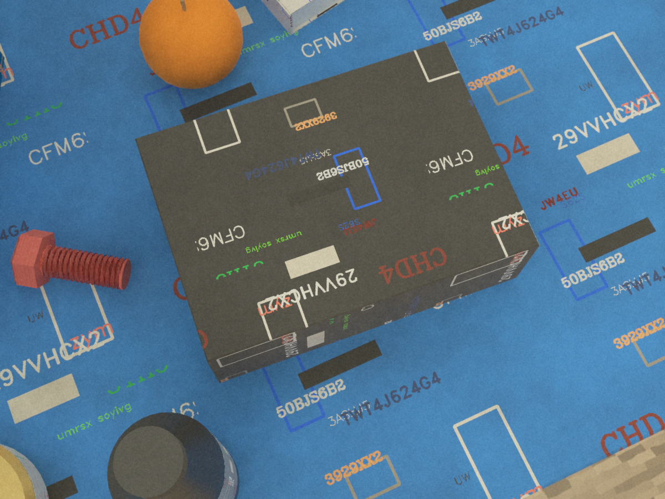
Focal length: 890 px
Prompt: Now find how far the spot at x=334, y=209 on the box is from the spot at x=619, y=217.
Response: 19.5 cm

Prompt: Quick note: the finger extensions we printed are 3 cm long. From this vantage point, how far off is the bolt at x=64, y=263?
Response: 52.8 cm

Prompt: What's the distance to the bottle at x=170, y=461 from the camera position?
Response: 37.9 cm

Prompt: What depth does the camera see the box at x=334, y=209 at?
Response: 49.9 cm

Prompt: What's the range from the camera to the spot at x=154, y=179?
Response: 50.3 cm

